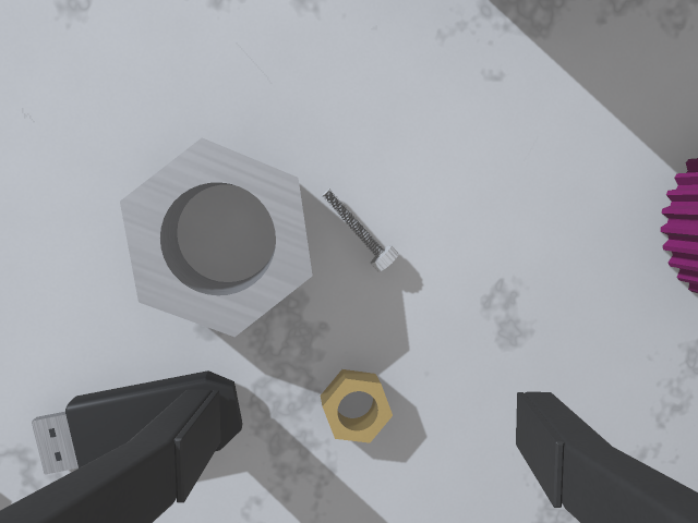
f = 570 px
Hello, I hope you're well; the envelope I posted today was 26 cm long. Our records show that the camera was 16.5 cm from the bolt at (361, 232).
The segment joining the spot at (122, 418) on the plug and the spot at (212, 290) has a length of 4.6 cm.
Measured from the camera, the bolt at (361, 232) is 16.5 cm away.
